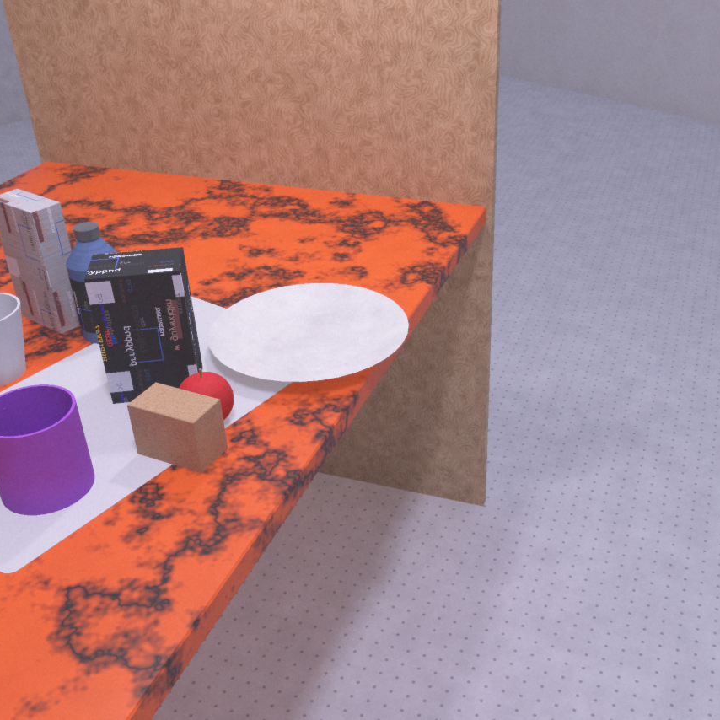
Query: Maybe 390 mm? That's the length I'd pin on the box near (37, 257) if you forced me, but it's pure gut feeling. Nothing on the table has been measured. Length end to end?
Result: 185 mm
